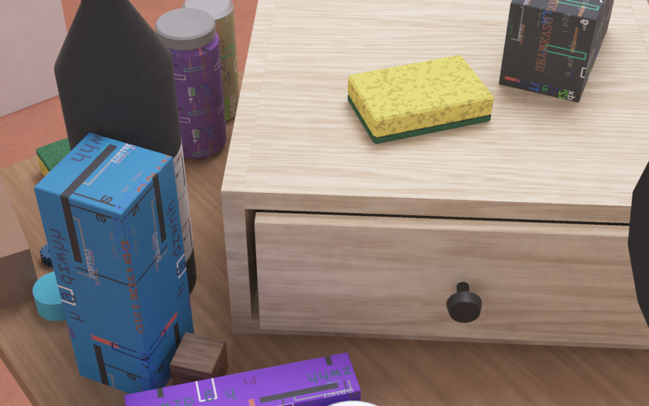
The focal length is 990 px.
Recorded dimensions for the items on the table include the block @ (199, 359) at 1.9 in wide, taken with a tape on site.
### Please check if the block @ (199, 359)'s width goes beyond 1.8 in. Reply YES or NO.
YES

